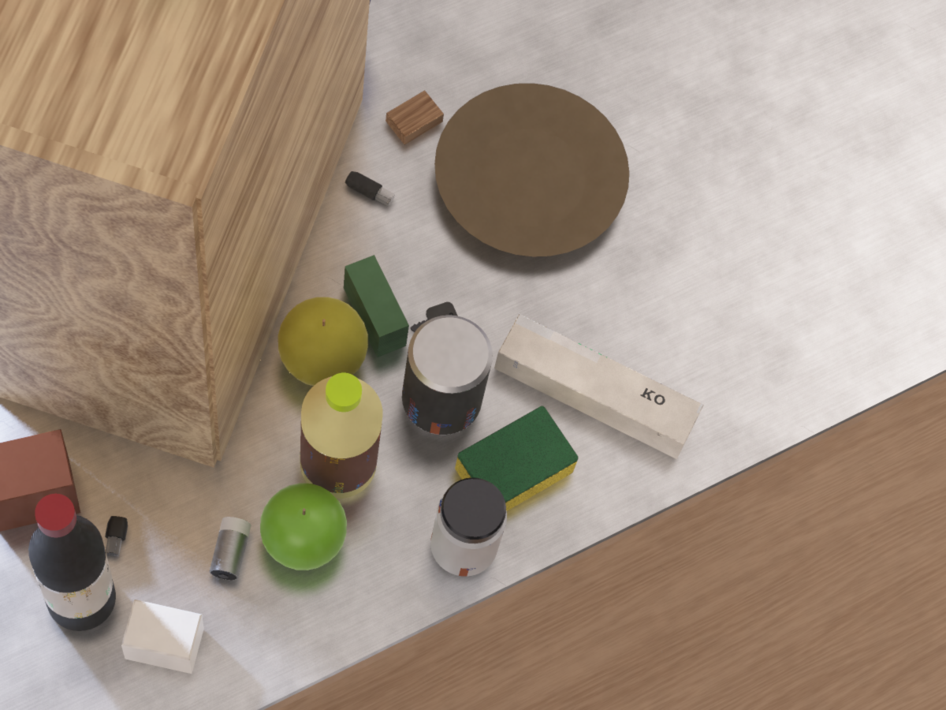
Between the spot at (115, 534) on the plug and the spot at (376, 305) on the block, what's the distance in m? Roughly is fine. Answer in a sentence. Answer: Measured point to point, the spot at (115, 534) on the plug and the spot at (376, 305) on the block are 0.3 m apart.
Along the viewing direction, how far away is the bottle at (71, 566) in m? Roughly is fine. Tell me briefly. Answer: The depth of the bottle at (71, 566) is 1.6 m.
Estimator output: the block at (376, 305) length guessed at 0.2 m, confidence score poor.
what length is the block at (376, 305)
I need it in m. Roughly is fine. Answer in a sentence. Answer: The longest visible dimension of the block at (376, 305) is 0.1 m.
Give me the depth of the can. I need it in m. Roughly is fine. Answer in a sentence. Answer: The distance between the lens and the can is 1.8 m.
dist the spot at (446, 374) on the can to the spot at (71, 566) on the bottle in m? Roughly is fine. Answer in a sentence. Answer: Measured point to point, the spot at (446, 374) on the can and the spot at (71, 566) on the bottle are 0.4 m apart.
